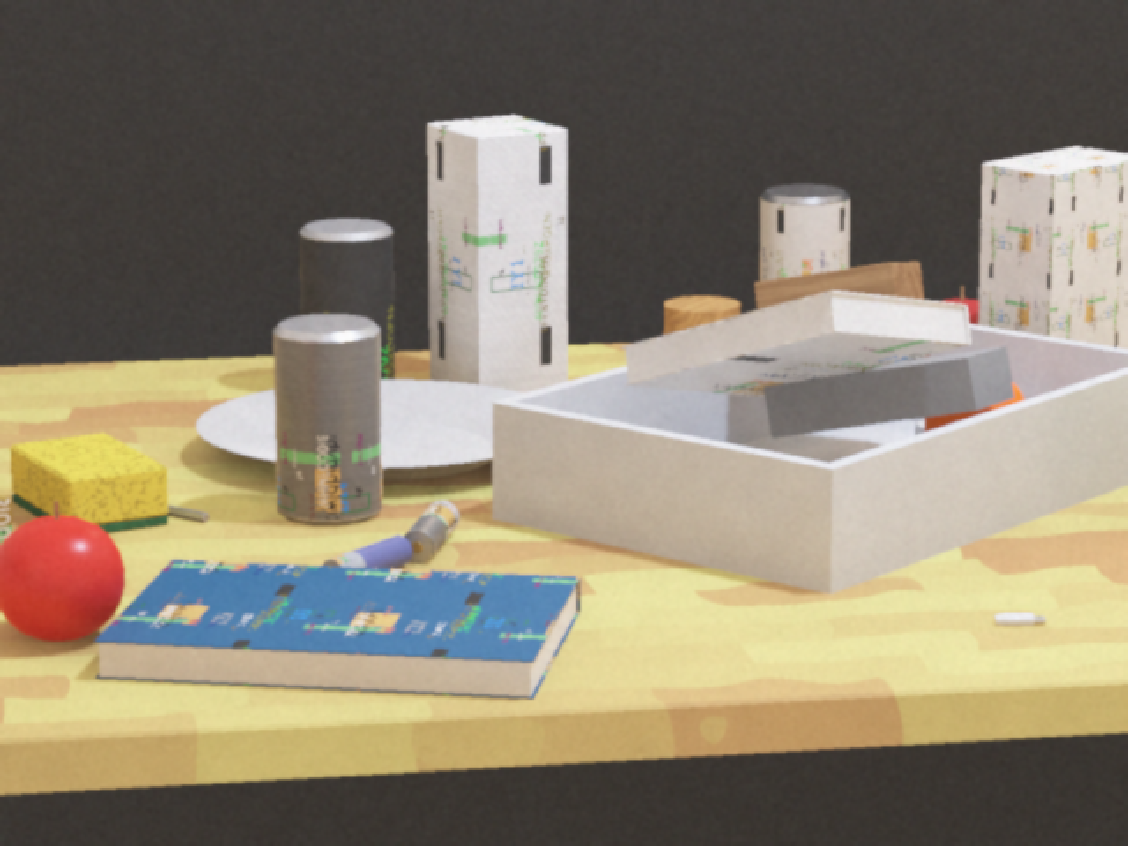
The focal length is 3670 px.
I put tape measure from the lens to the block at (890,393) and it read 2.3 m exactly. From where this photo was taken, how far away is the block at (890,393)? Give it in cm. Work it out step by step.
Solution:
Depth = 230.0 cm (as stated)
Answer: 230.0 cm
